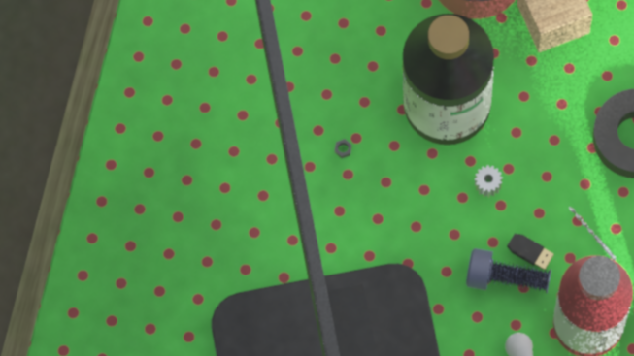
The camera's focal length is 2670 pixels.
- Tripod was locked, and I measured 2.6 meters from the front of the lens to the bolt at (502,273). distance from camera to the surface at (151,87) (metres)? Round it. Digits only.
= 2.7
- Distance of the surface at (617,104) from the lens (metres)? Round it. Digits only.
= 2.6
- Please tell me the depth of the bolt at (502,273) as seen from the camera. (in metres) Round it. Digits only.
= 2.6
